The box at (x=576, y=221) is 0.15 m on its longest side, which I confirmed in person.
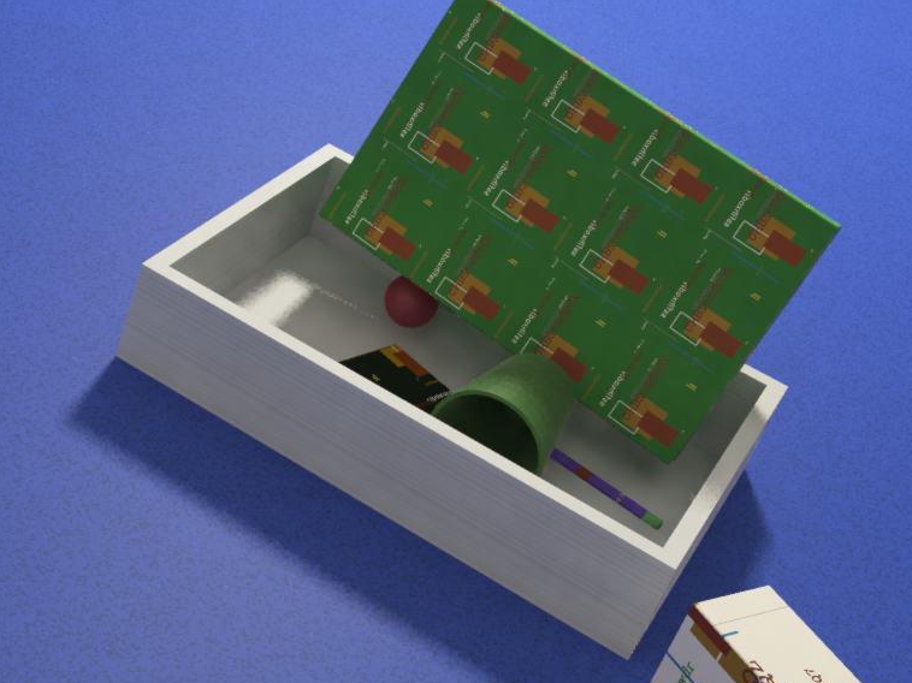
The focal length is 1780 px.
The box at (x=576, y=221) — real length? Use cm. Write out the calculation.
Real size ≈ 15.0 cm (from the question)
No estimate is needed, so the answer is 15.0 cm.
